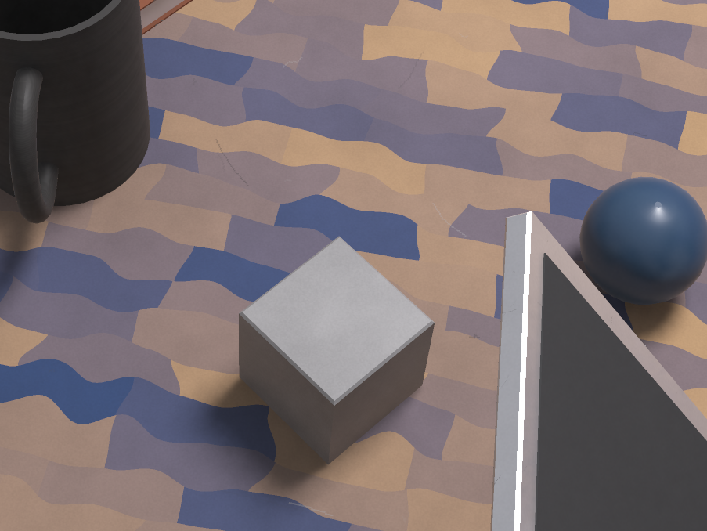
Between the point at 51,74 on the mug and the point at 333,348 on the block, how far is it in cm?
14.5
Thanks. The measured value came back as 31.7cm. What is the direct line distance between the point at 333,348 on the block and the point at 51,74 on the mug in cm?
31.7
